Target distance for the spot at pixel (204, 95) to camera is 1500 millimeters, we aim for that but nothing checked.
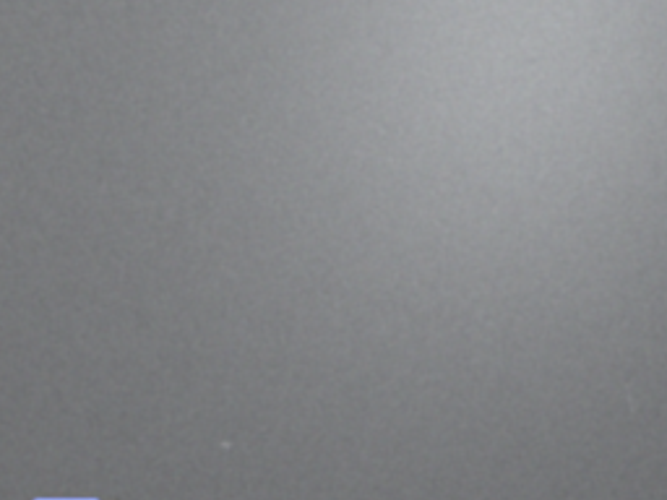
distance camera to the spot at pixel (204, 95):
359 millimeters
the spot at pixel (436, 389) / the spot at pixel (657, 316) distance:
64 millimeters
